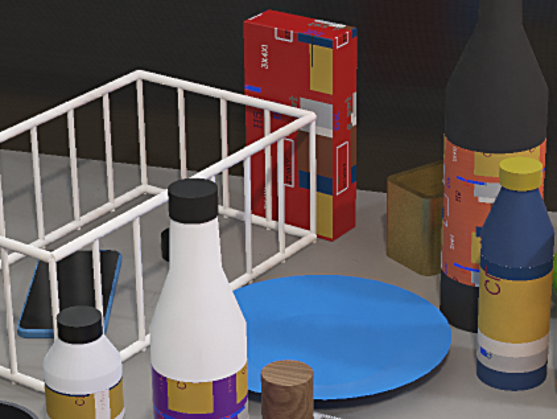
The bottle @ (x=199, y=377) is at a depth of 1116 millimeters.
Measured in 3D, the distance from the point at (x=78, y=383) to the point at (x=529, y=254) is 329 millimeters.
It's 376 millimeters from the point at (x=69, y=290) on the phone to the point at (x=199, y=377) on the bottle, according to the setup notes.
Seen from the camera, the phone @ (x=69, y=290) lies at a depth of 1472 millimeters.
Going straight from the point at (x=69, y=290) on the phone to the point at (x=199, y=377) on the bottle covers 376 millimeters.
